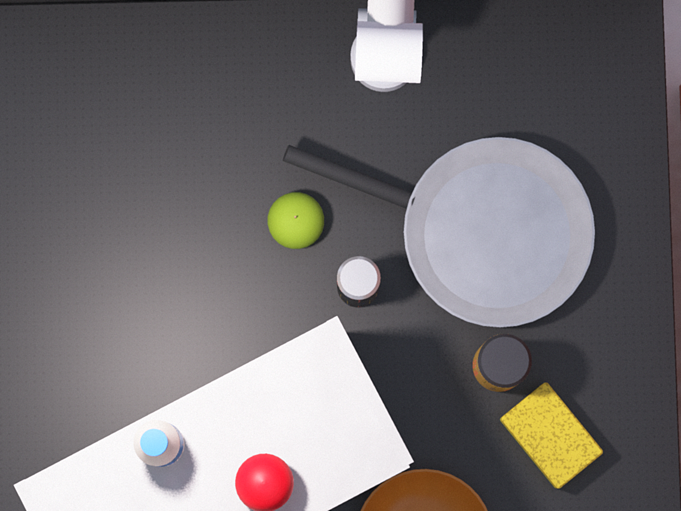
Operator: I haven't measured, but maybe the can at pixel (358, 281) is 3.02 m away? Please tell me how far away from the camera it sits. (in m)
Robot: Somewhere near 2.89 m.
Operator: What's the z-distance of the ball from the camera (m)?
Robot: Roughly 2.65 m from the viewpoint.
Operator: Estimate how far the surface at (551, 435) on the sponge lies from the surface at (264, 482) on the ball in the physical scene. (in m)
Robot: Looks like 0.47 m.
